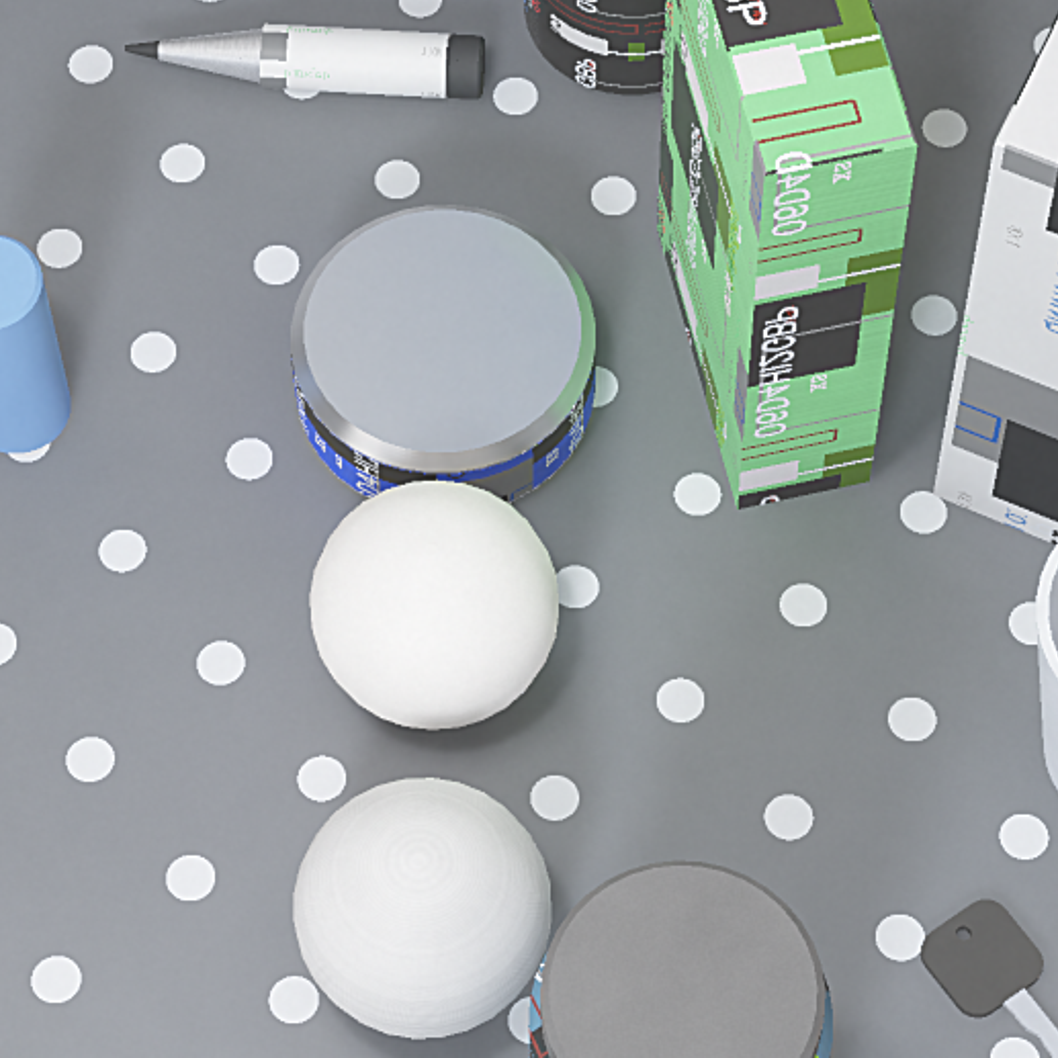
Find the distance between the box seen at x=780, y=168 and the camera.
38.8 in or so.
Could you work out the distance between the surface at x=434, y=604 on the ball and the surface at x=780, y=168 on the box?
6.2 in
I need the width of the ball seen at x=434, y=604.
2.6 in, roughly.
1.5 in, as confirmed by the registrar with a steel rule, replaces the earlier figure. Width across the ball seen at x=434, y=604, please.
It's 1.5 in, as stated.
